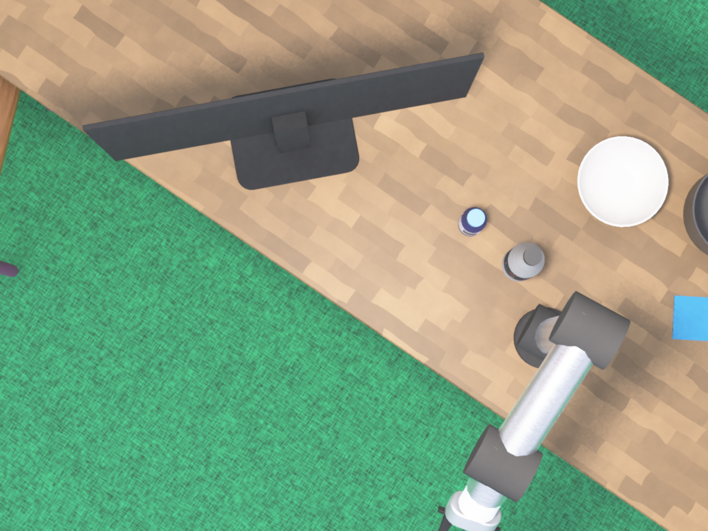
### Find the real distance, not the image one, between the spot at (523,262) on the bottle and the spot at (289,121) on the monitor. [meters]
Roughly 0.45 metres.

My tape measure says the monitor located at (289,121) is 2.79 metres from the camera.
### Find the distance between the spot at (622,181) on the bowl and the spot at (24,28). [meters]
It comes to 1.1 metres.

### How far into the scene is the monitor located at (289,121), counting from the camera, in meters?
Using the given value, 2.79 metres.

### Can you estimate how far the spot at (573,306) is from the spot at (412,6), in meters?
0.84 metres

